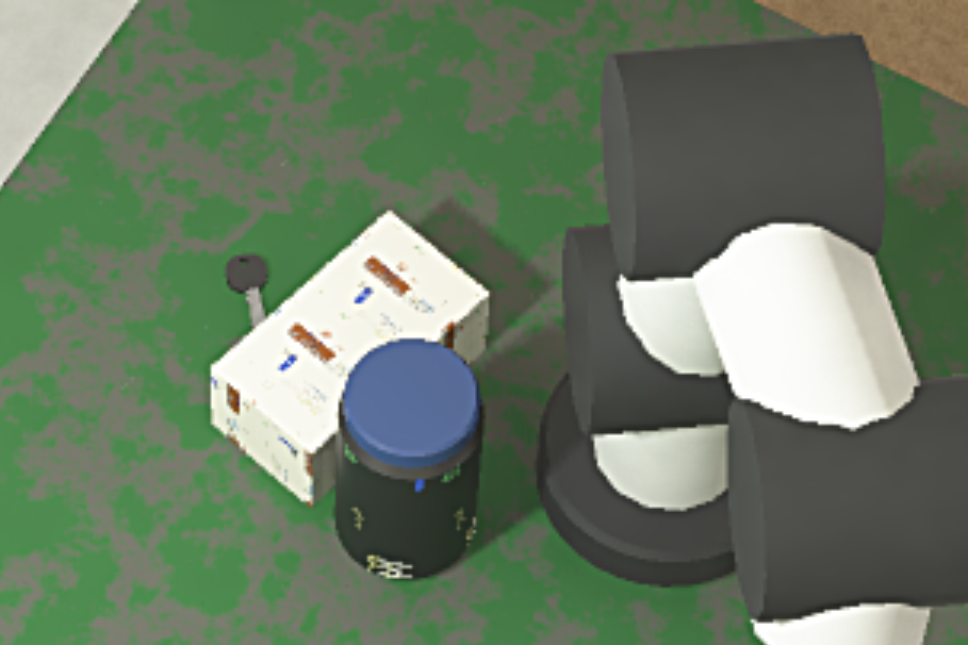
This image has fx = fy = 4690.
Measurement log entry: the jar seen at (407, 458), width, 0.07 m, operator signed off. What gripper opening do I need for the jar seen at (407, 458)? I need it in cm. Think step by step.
Physical span = 7.0 cm (as stated)
Answer: 7.0 cm
